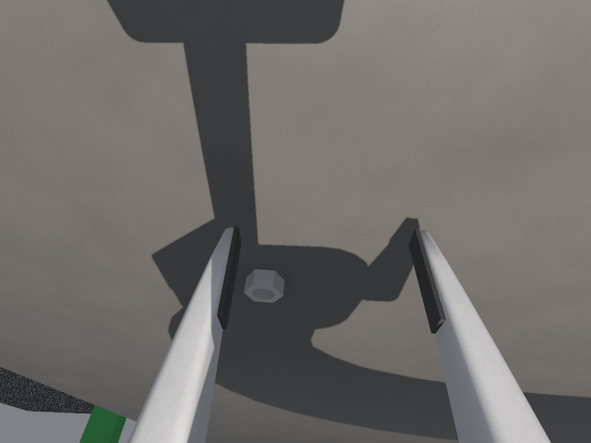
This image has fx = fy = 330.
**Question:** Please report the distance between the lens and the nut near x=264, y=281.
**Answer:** ~7 inches

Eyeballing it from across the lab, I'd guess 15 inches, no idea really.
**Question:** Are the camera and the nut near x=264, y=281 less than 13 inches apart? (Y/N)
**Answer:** Y

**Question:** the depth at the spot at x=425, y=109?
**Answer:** ~4 inches

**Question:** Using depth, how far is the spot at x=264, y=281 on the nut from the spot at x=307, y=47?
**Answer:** ~5 inches

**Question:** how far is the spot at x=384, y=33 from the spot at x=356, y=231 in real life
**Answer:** ~3 inches

